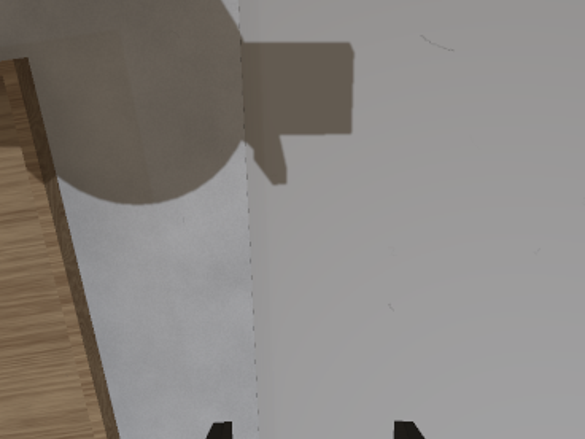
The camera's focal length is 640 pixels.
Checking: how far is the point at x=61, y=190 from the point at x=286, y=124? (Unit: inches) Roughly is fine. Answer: 3 inches.
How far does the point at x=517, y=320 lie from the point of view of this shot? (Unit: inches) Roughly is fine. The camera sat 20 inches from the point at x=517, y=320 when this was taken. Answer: 20 inches.
